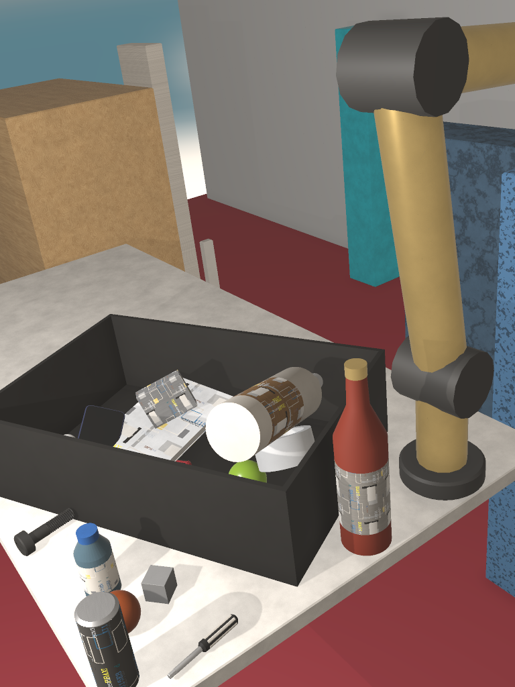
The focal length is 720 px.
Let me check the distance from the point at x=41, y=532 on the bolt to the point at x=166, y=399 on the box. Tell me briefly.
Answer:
31.3 centimetres
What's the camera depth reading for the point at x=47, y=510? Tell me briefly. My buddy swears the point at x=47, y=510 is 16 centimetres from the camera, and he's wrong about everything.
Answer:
Close to 122.7 centimetres.
